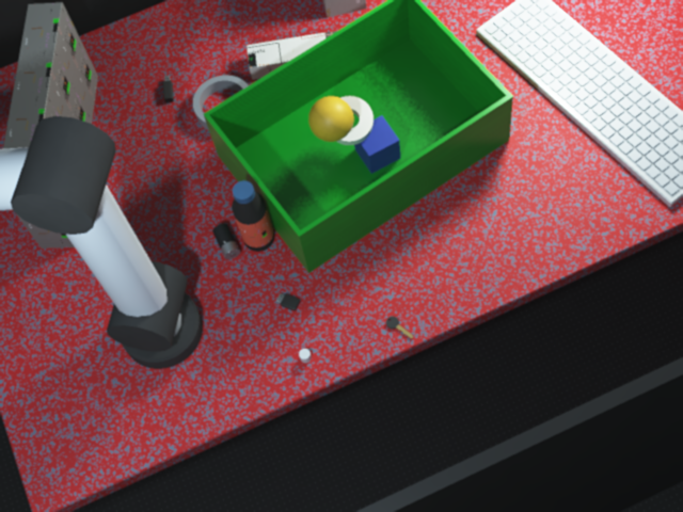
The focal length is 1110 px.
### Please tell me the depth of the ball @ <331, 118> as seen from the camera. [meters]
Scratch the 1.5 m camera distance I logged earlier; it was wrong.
1.6 m

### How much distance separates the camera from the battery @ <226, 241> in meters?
1.7 m

